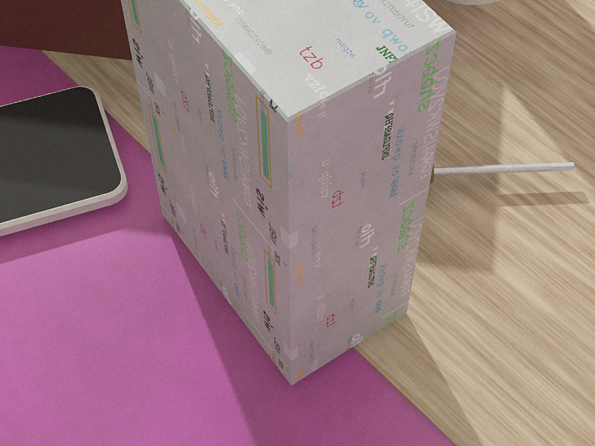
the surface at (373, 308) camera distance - 39.8 cm
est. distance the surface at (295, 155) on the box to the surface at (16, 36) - 26.5 cm
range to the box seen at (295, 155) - 28.6 cm
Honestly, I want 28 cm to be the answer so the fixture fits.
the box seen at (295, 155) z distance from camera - 28.6 cm
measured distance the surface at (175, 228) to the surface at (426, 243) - 10.8 cm
